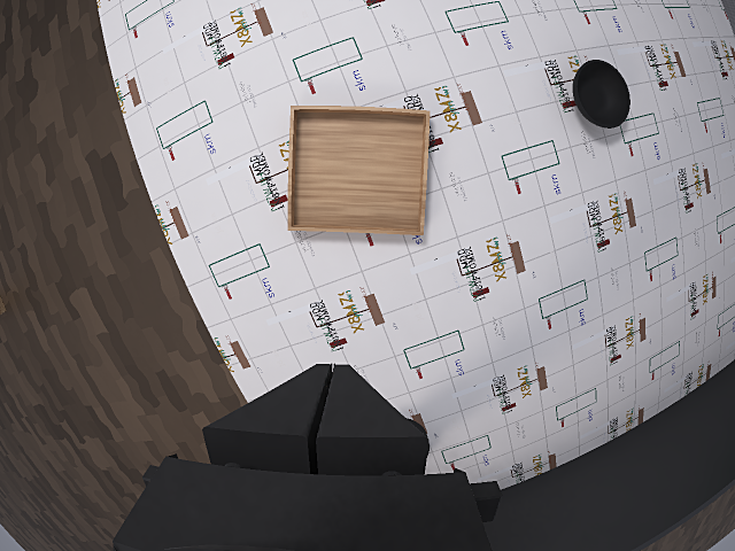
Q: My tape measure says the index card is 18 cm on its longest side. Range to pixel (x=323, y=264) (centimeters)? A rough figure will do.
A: 40
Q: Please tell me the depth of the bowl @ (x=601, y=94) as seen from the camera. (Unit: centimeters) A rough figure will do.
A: 34
